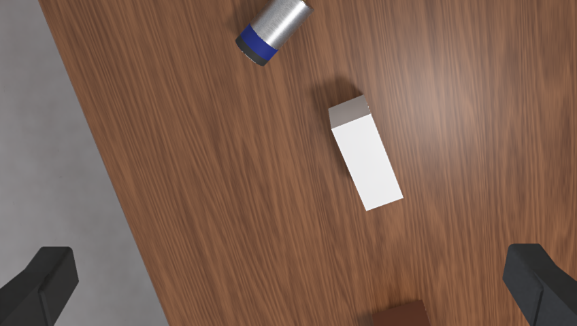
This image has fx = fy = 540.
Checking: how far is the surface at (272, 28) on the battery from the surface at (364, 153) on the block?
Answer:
4 inches.
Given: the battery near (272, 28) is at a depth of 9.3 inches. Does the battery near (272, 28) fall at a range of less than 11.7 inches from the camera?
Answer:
Yes.
